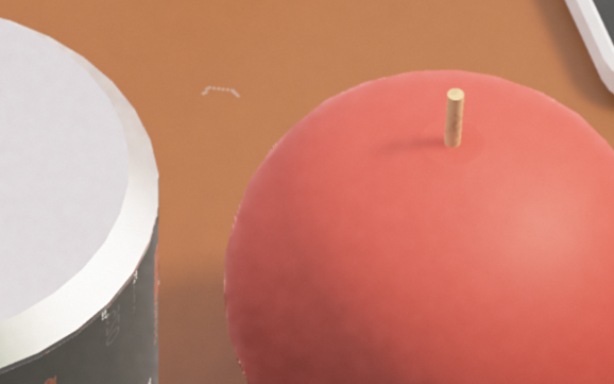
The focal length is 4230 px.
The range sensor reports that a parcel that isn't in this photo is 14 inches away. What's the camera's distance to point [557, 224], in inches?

25.4

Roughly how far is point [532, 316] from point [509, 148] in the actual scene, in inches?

1.1

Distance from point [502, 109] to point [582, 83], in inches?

3.8

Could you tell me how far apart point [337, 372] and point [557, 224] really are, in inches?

1.6

